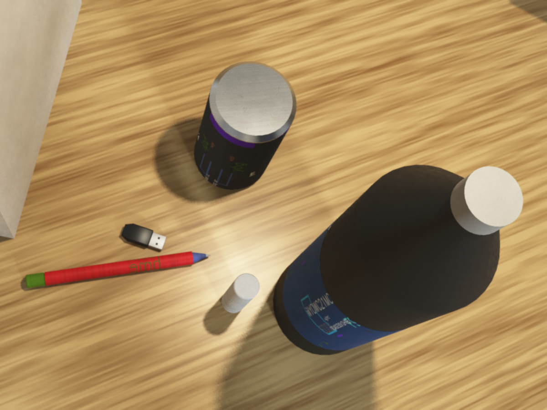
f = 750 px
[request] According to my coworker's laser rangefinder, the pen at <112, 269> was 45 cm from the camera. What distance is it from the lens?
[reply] 45 cm
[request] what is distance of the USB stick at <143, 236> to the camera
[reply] 46.2 cm
